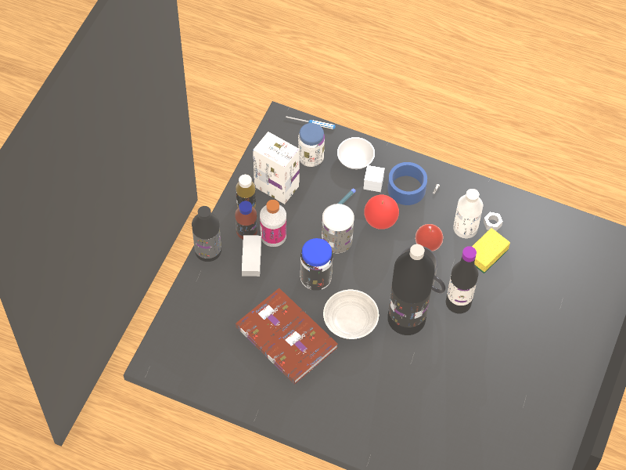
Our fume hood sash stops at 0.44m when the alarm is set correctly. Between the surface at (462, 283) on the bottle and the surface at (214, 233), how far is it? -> 0.58m
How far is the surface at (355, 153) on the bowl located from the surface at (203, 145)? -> 0.9m
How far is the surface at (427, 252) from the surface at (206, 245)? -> 0.51m
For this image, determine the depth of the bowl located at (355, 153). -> 3.44m
